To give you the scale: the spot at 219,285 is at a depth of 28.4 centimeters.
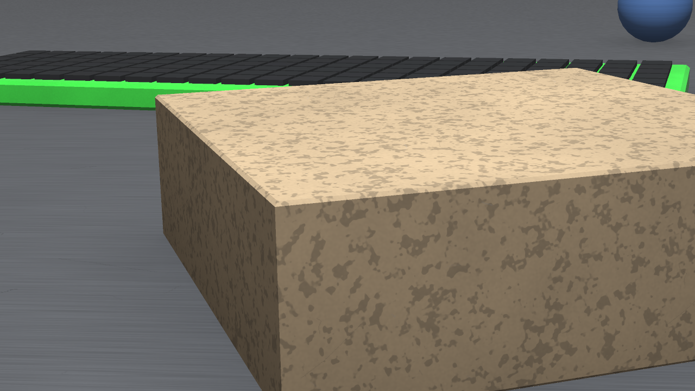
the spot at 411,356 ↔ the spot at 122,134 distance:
35.6 centimeters
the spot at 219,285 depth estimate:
28.4 centimeters
